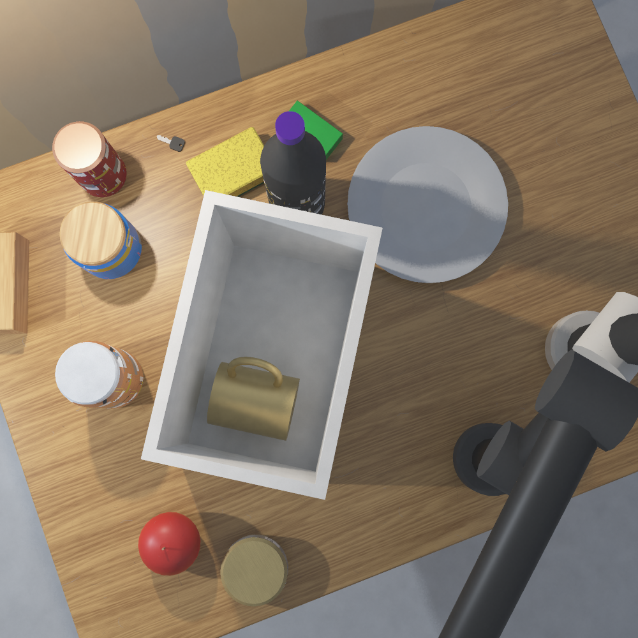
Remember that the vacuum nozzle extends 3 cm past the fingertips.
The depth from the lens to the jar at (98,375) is 97 cm.
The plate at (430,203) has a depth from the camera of 113 cm.
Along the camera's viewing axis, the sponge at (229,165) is 111 cm out.
